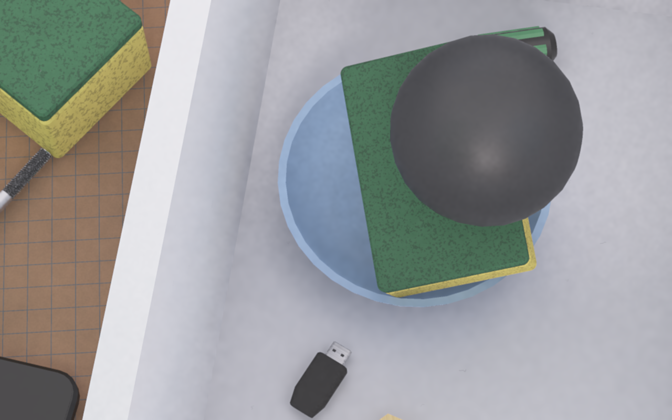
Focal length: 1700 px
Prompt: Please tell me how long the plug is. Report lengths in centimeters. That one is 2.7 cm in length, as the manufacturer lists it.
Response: 2.7

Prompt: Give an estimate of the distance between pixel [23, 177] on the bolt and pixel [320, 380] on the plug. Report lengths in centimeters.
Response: 13

